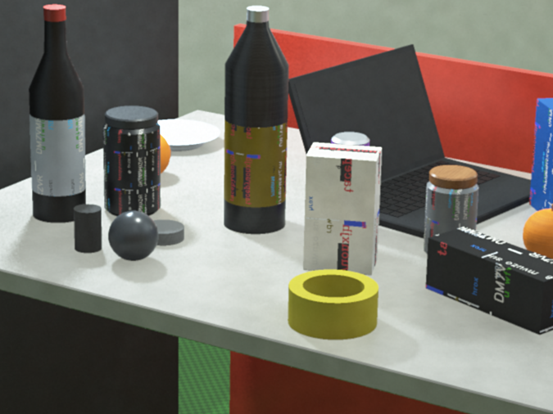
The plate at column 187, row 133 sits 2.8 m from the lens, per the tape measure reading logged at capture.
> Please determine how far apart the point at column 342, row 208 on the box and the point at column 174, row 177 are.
approximately 0.46 m
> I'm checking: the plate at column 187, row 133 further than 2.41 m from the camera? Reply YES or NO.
YES
